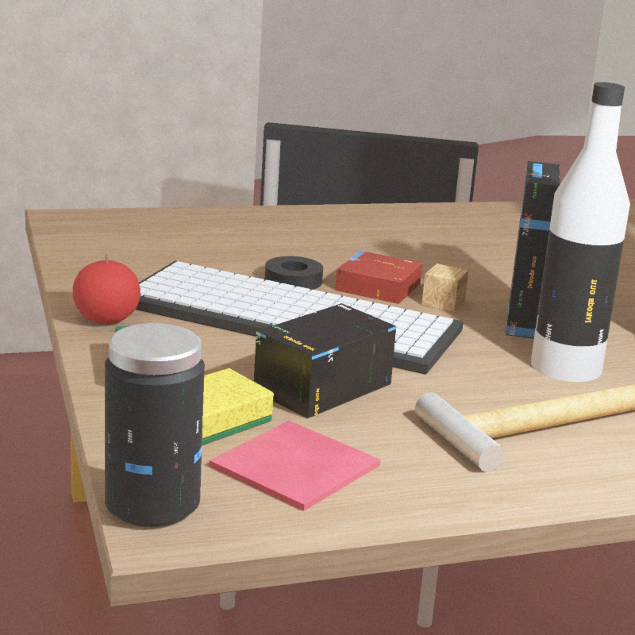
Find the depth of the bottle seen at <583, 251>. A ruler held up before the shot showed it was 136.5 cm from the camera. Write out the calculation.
Depth = 136.5 cm, as given
There's nothing to calculate: the depth is 136.5 cm.
